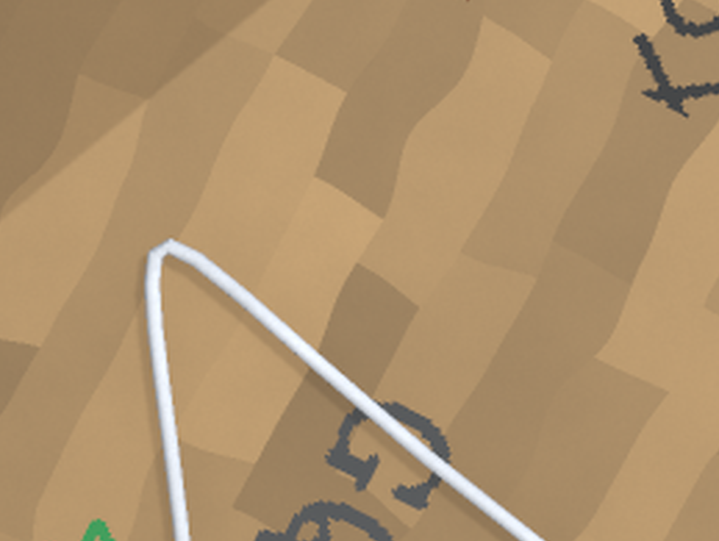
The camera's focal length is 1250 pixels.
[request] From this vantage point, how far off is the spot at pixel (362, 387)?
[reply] It's roughly 239mm from the lens.
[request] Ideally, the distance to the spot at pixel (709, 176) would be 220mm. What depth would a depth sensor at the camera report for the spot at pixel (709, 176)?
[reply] The spot at pixel (709, 176) sits about 236mm away.
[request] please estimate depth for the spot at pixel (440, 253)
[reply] Maybe 237mm.
